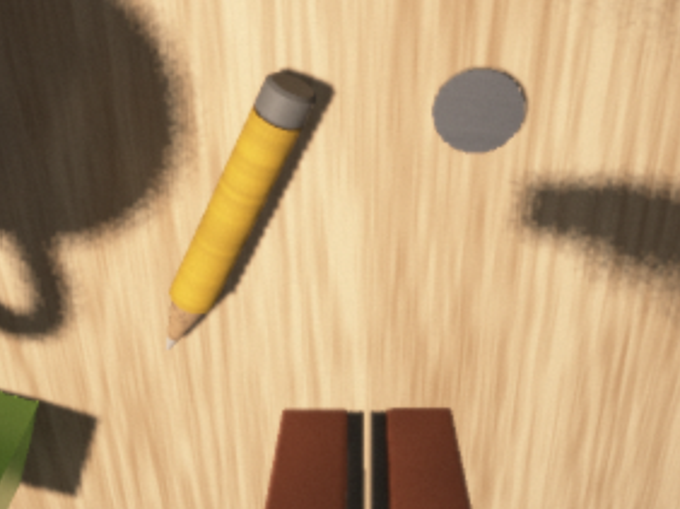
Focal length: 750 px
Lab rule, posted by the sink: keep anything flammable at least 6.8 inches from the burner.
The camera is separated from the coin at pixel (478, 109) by 6.8 inches.
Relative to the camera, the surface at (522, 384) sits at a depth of 8.9 inches.
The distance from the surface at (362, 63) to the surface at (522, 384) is 4.3 inches.
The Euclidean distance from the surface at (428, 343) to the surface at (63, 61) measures 4.8 inches.
